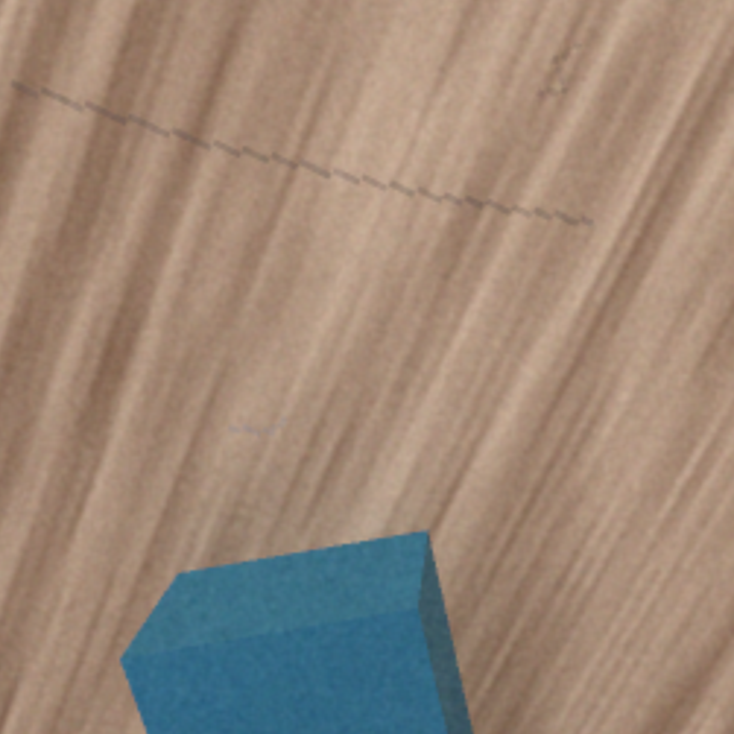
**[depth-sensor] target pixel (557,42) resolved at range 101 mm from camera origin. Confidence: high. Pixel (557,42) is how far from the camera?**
The camera is 101 mm from pixel (557,42).

